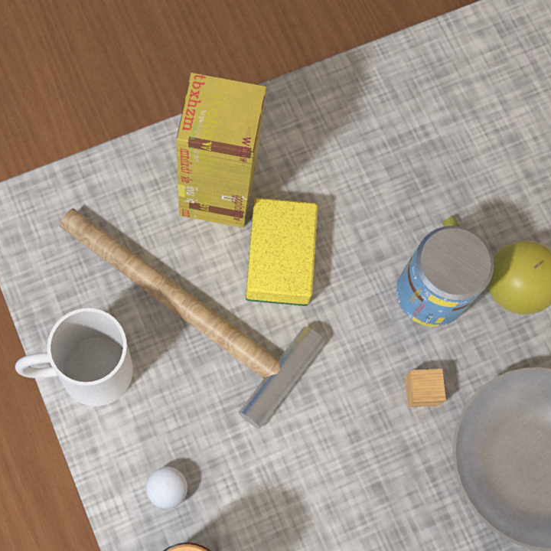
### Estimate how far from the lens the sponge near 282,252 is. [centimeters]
Around 108.9 centimetres.

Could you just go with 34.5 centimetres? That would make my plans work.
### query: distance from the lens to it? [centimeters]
Around 108.9 centimetres.

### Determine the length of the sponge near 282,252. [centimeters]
Around 10.5 centimetres.

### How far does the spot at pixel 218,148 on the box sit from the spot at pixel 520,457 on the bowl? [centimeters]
Around 43.4 centimetres.

